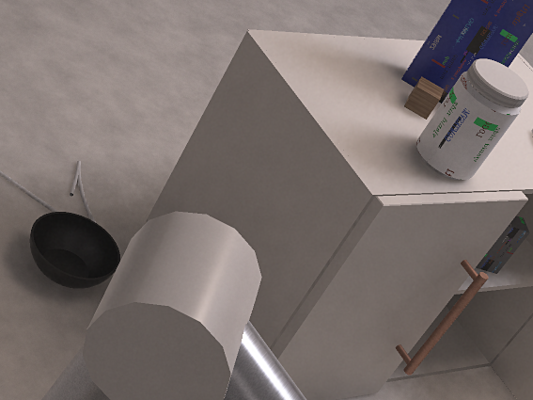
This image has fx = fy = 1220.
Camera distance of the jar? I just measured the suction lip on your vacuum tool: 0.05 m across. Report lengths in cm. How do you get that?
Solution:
Physical size: about 12.7 cm
Opposite edges: (437, 171), (507, 68)
Size in pixels = sqrt((507 - 437)^2 + (171 - 68)^2) = 125 px
Depth = focal length * physical size / size in pixels = 1220 * 12.7 / 125 = 124.0 cm
